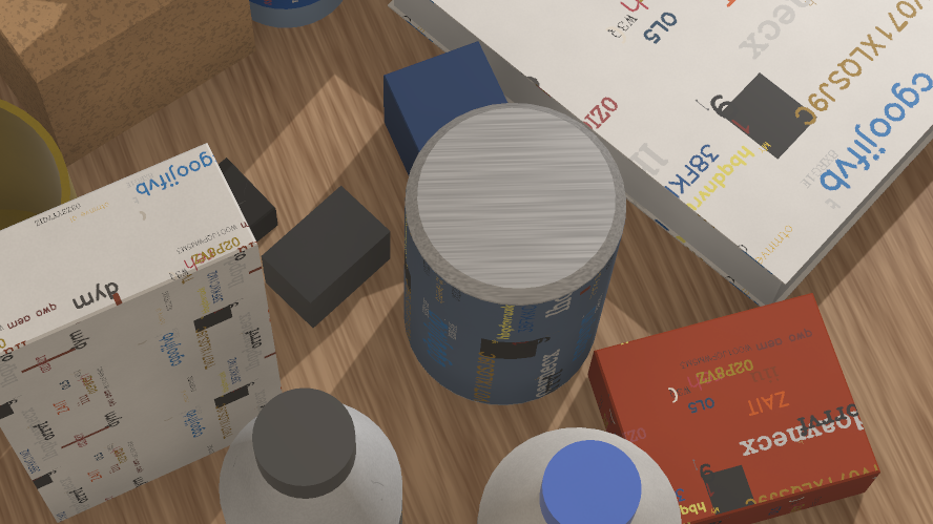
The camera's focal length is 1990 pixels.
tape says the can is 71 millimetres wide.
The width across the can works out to 71 millimetres.
